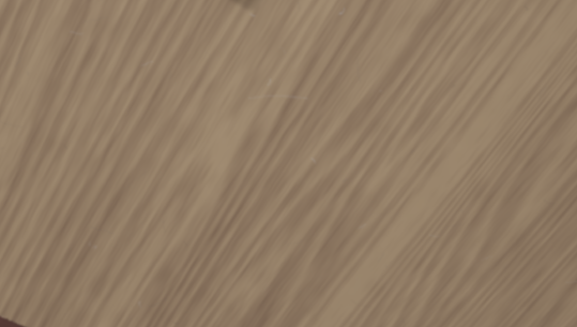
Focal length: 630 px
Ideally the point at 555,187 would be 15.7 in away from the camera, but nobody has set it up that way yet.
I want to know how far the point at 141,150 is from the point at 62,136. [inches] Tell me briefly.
Between the point at 141,150 and the point at 62,136, the distance is 1.8 in.
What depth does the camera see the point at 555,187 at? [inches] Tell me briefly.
Relative to the camera, the point at 555,187 sits at a depth of 16.1 in.
